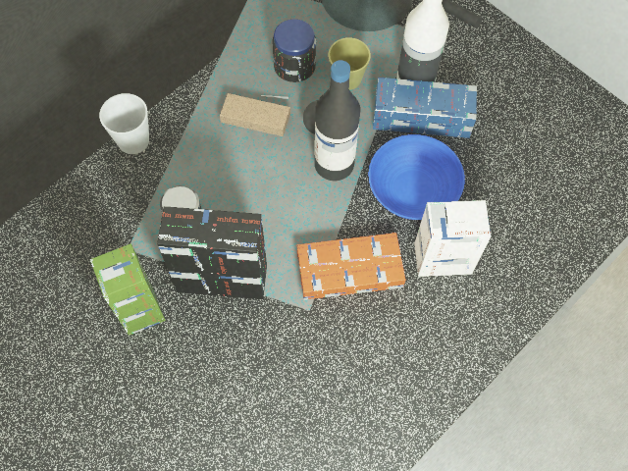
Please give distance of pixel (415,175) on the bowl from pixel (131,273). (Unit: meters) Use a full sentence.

The 3D distance between pixel (415,175) on the bowl and pixel (131,273) comes to 0.58 m.

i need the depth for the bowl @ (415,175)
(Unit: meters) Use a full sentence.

The range from the camera to the bowl @ (415,175) is 1.53 m.

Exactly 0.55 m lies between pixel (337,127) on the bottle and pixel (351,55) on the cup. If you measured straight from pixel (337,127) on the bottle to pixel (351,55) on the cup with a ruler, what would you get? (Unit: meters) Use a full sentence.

Taking depth into account, pixel (337,127) on the bottle and pixel (351,55) on the cup are 0.55 m apart.

